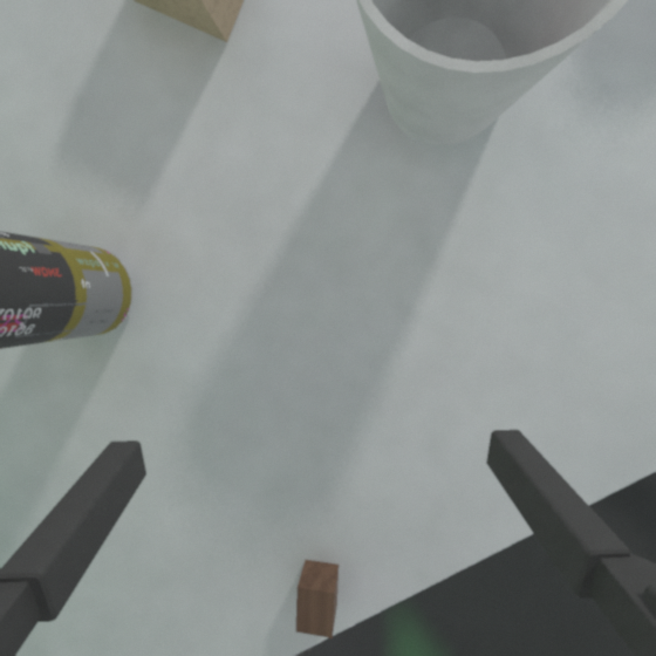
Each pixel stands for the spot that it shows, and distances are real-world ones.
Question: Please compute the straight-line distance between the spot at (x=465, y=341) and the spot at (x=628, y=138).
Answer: 123 millimetres

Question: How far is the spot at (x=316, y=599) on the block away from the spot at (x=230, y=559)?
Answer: 63 millimetres

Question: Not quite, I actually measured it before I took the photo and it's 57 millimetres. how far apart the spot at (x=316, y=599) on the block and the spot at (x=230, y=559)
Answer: 57 millimetres

